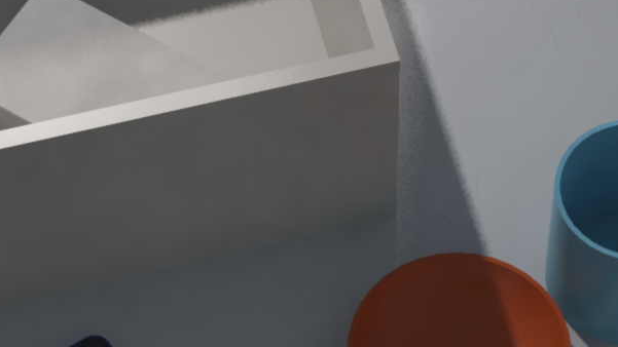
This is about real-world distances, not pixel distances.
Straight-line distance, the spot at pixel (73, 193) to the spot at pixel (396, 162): 0.19 meters.
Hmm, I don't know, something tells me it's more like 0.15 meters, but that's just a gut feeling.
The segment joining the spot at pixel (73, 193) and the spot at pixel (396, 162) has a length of 0.19 meters.
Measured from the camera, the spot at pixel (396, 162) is 1.69 meters away.
